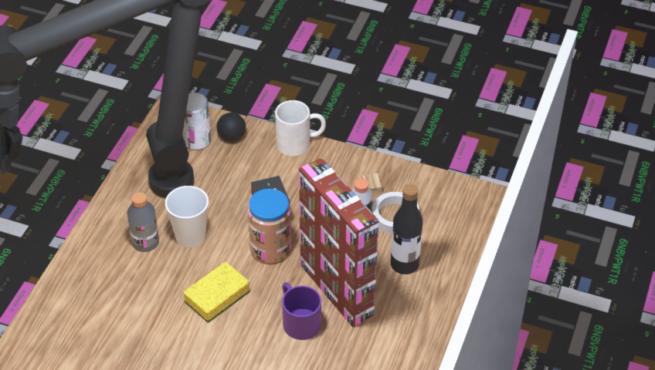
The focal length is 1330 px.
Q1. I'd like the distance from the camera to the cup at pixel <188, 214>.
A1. Roughly 2.82 m.

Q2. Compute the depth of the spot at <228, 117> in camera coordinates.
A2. Roughly 2.97 m.

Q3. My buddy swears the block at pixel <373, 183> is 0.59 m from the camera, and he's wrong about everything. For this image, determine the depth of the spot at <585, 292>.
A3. Roughly 3.72 m.

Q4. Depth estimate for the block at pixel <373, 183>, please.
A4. Roughly 2.9 m.

